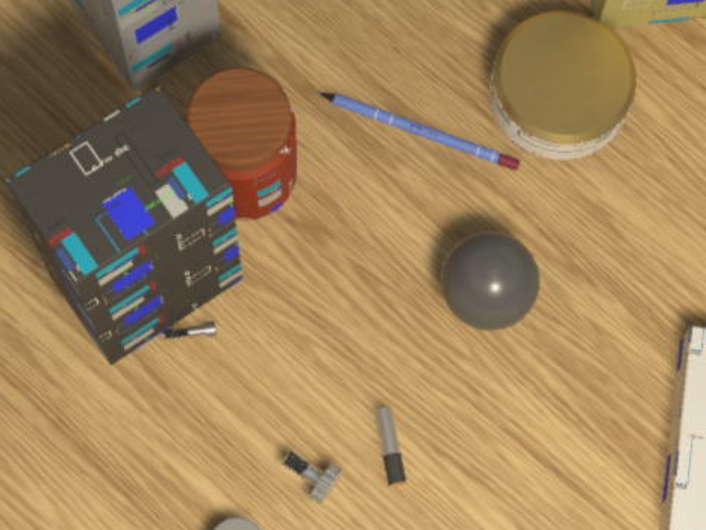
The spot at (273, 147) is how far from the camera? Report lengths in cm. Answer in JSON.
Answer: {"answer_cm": 100.6}
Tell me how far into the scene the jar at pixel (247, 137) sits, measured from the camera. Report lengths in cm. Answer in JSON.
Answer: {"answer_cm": 100.7}
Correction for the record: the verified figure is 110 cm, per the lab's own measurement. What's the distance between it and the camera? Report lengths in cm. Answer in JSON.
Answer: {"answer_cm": 110}
